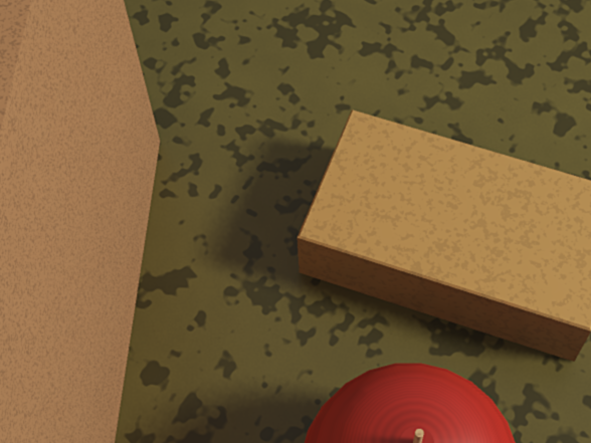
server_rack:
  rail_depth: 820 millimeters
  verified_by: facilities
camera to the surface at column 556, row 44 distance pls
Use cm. 47.8 centimeters
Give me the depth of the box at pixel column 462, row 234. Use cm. 39.6 centimeters
